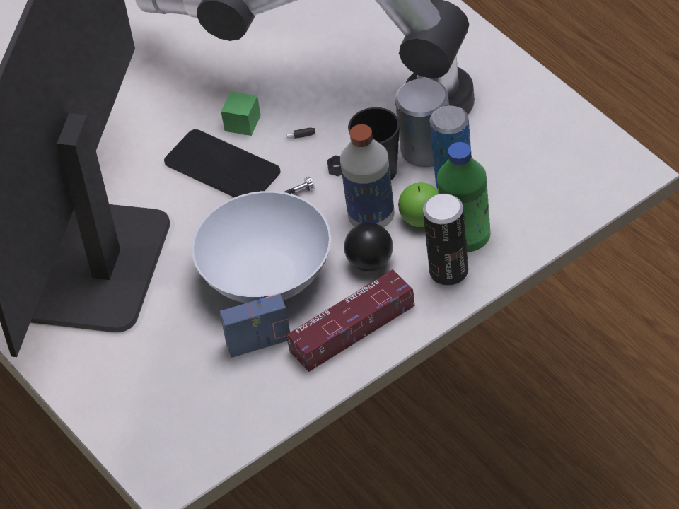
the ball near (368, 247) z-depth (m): 3.33
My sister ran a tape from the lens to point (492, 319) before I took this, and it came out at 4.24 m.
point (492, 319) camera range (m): 4.24
